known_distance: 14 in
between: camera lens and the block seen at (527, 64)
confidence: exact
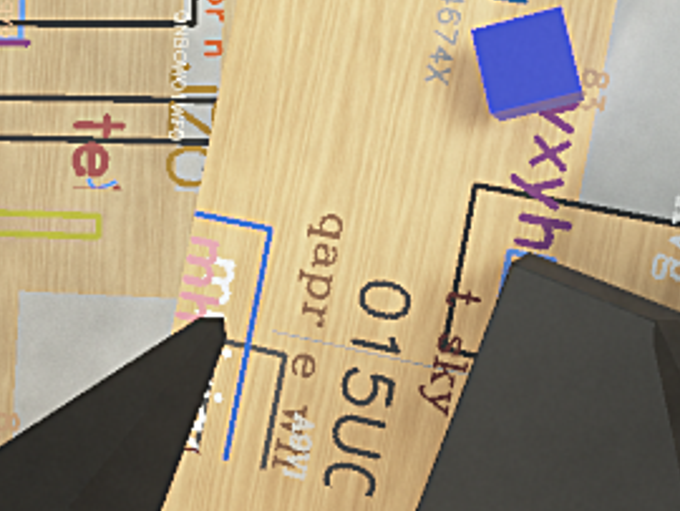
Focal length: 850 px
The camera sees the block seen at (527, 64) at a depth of 14 in.
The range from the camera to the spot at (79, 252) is 18 in.
